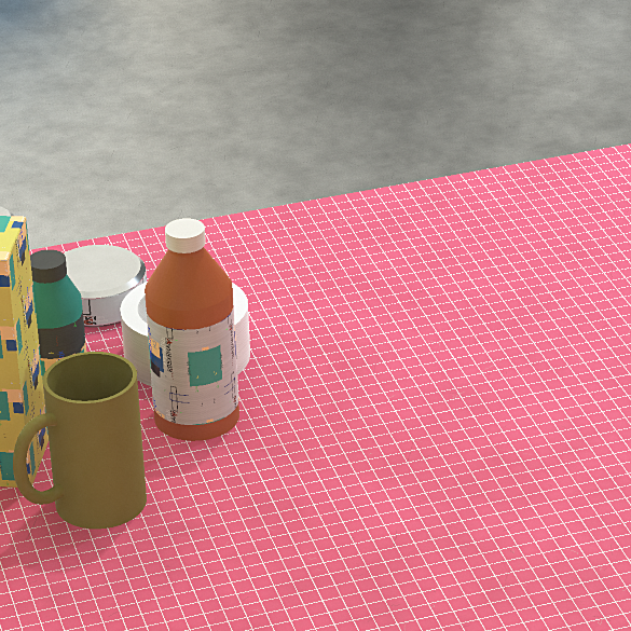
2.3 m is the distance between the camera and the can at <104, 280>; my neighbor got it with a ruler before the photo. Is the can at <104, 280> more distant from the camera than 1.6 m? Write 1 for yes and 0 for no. 1
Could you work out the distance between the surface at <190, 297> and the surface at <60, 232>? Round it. Measured point to point, the surface at <190, 297> and the surface at <60, 232> are 1.8 m apart.
